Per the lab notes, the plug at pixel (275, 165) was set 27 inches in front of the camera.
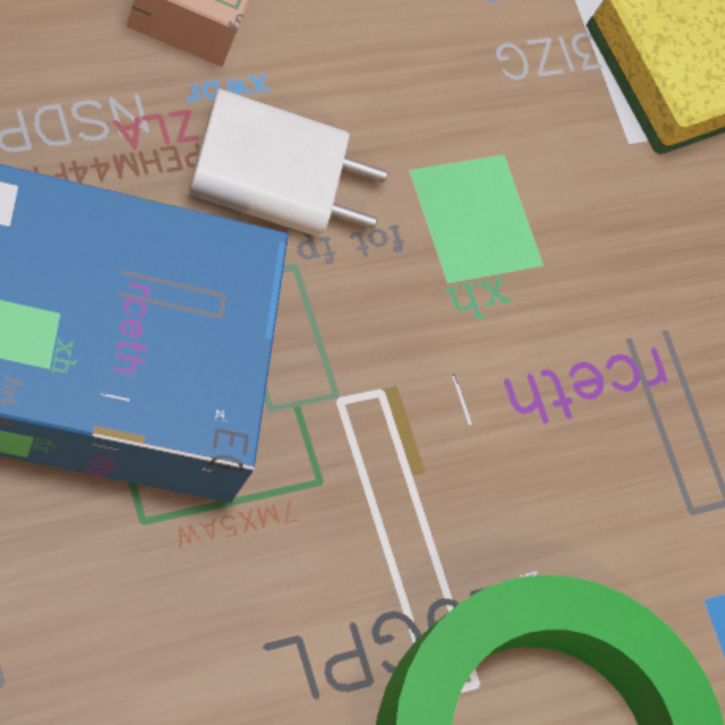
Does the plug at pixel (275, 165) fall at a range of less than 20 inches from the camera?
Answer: Nope.
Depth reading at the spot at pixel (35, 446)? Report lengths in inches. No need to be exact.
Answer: 24 inches.
